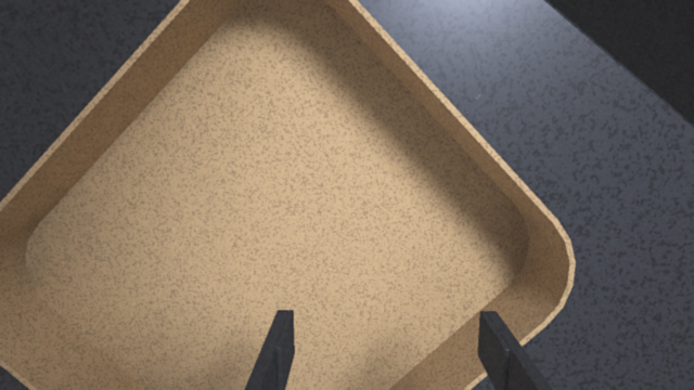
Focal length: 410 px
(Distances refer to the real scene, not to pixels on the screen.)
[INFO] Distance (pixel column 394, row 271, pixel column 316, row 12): 12.9 cm
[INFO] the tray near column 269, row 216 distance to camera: 20.4 cm
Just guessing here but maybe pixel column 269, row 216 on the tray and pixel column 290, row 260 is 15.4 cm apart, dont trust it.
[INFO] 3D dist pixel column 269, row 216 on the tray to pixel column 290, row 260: 2.5 cm
